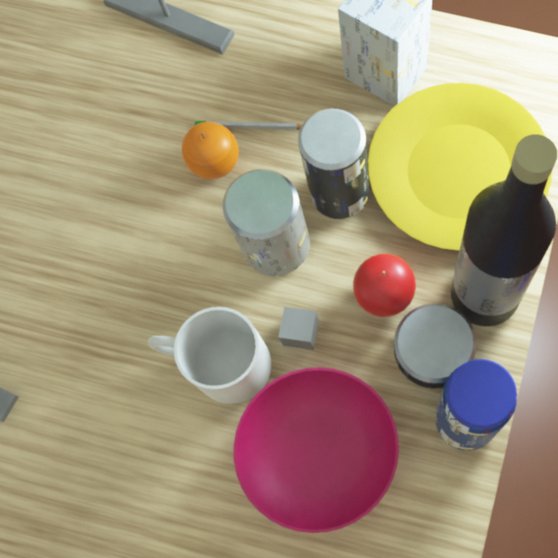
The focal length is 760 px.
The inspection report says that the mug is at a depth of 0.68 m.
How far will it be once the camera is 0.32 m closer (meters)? 0.36 m
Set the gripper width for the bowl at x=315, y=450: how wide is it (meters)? 0.138 m
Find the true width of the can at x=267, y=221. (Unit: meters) 0.058 m
